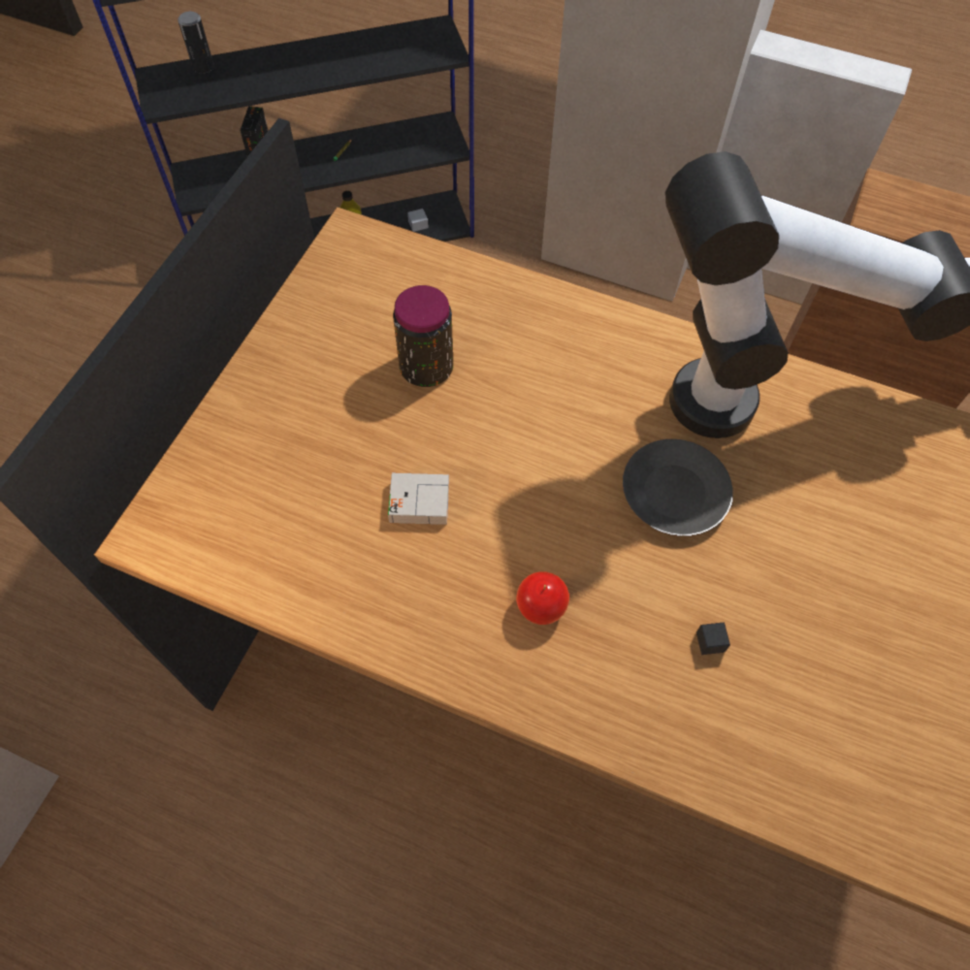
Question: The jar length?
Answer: Estimated 0.157 m.

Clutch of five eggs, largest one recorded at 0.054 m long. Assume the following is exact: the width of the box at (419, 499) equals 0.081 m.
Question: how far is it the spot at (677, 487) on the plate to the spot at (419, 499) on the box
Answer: Straight line: 0.376 m.

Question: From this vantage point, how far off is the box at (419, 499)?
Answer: The depth is 1.268 m.

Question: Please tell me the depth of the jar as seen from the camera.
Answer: It's 1.279 m away.

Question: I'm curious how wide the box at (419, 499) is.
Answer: 0.081 m wide.

